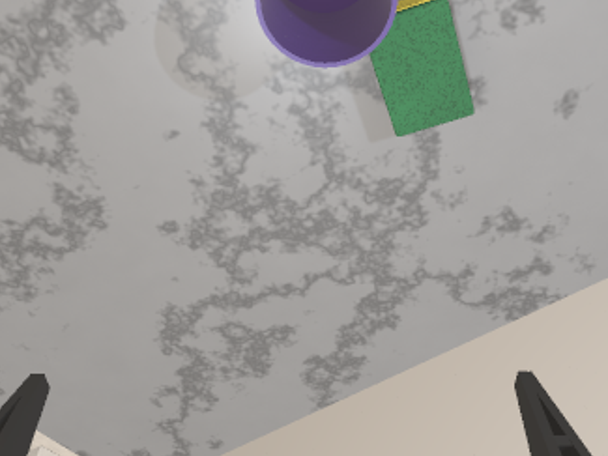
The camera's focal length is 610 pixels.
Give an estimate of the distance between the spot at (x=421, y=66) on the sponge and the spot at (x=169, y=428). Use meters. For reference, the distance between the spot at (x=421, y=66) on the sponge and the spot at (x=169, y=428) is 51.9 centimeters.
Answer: 0.519 m
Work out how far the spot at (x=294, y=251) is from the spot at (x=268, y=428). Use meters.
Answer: 0.27 m
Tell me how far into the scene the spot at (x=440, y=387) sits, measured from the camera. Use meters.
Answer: 0.761 m
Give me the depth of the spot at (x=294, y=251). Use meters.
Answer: 0.563 m
